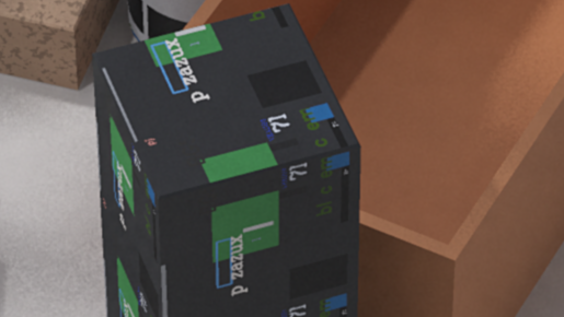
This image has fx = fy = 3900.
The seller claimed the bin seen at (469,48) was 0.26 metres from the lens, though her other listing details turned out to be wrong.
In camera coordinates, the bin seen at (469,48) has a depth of 1.5 metres.
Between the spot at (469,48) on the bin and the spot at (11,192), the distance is 0.19 metres.
